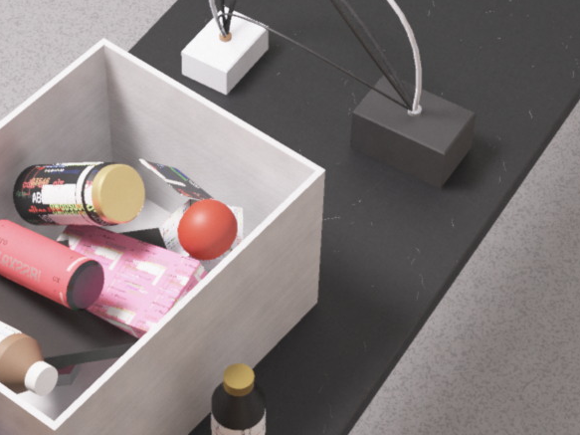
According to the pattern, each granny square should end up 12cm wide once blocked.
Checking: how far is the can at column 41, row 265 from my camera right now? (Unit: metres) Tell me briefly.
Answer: Looks like 1.78 meters.
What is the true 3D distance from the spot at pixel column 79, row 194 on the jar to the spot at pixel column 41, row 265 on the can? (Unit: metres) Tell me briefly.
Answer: About 0.09 meters apart.
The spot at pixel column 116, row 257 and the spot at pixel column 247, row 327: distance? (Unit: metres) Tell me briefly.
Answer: Just about 0.15 meters.
